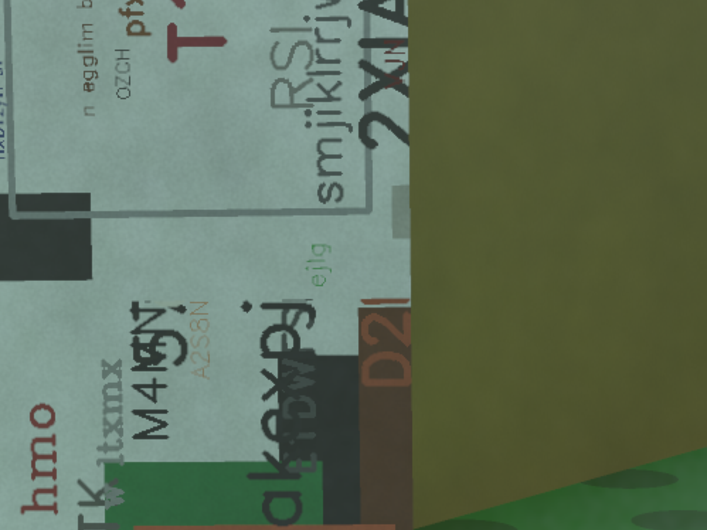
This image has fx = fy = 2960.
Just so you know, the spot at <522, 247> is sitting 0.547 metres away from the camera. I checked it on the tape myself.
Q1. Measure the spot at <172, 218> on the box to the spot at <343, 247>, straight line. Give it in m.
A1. 0.024

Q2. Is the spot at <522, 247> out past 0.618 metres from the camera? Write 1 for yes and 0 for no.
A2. 0

